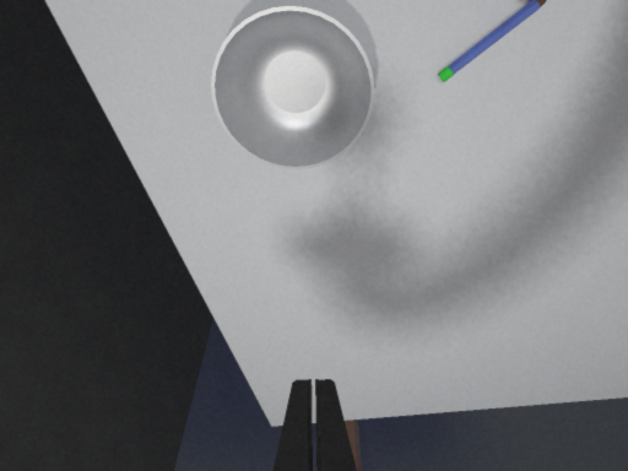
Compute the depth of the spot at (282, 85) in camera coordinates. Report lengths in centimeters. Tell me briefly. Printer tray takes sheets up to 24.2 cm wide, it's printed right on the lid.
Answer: 37.5 cm.
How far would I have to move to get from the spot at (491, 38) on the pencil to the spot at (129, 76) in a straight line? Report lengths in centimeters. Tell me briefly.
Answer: 32.7 cm or so.
